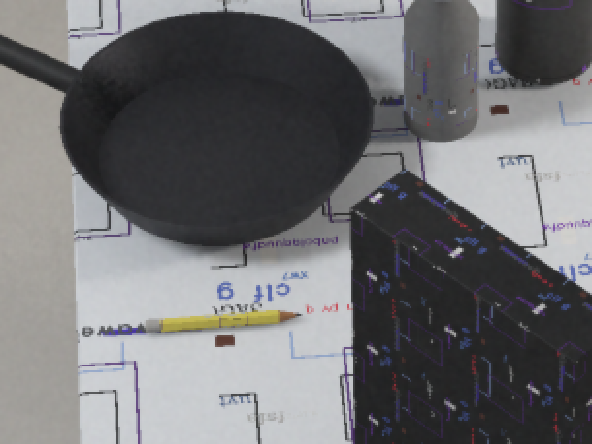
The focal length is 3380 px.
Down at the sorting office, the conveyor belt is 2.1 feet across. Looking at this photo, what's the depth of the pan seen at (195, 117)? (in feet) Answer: 8.7 feet
